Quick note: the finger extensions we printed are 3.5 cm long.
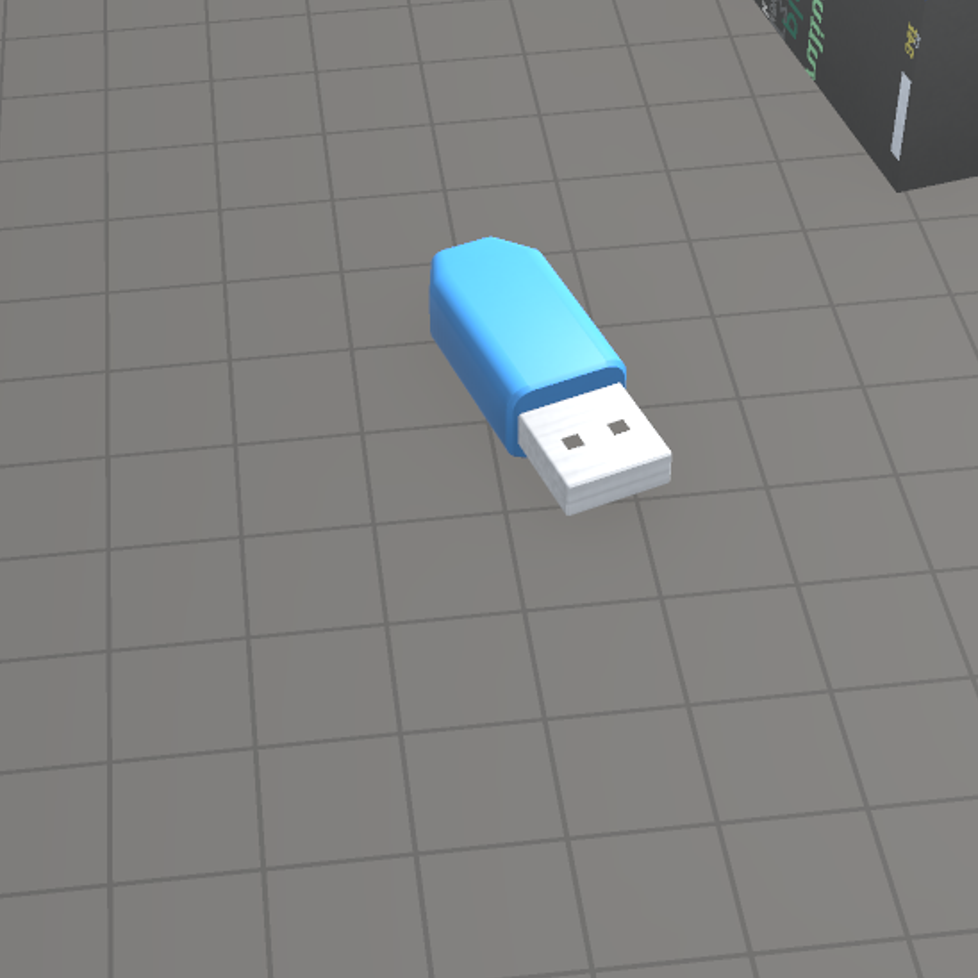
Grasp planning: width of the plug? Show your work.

Distance from the camera ~ 23.6 cm
Edges: (484, 413), (600, 336)
Size in pixels = sqrt((600 - 484)**2 + (413 - 336)**2) = 139 px
Focal length ~ 2220 px
Actual size = distance from the camera * size in pixels / focal length = 23.6 * 139 / 2220 = 1.5 cm
